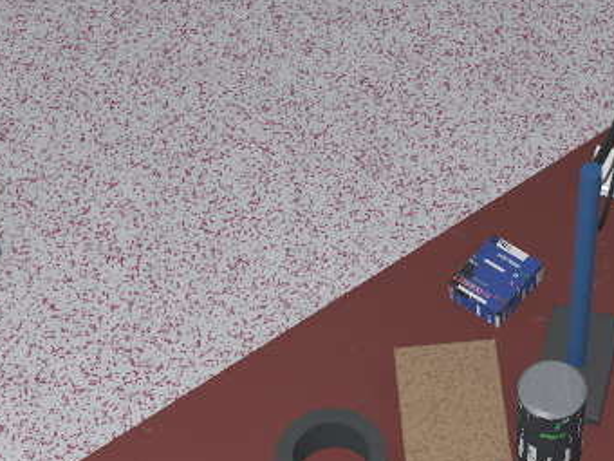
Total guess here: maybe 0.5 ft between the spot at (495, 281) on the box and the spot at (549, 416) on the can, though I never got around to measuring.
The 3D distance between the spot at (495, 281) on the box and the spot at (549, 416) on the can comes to 0.8 ft.
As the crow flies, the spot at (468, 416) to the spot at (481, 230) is 0.8 ft.
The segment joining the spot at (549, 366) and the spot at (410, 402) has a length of 0.5 ft.
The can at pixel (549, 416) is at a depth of 5.9 ft.
